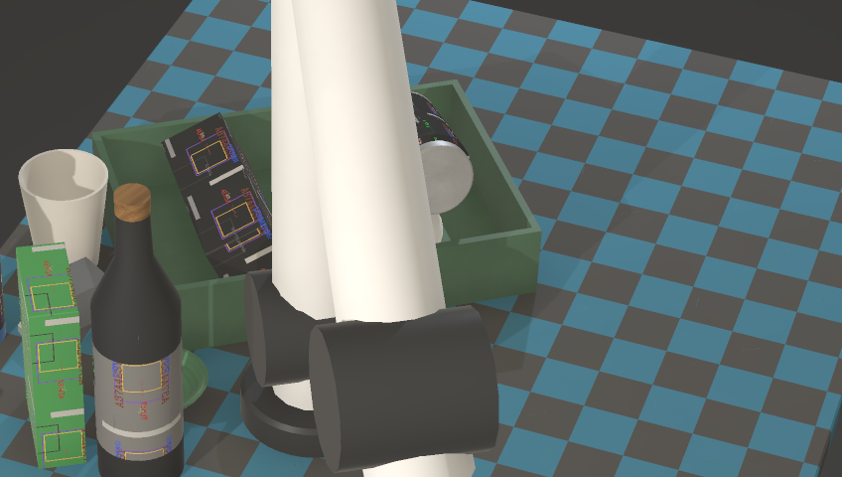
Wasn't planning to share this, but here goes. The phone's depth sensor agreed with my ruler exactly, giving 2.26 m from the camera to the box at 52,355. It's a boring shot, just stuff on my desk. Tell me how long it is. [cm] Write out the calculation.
Depth ≈ 226.0 cm, as given
Opposite edges: (44, 244), (60, 465)
Apparent size = √((60 − 44)² + (465 − 244)²) = 222 px
Focal length ≈ 2580 px
True size = depth × apparent size ÷ focal length = 226.0 × 222 ÷ 2580 = 19.4 cm
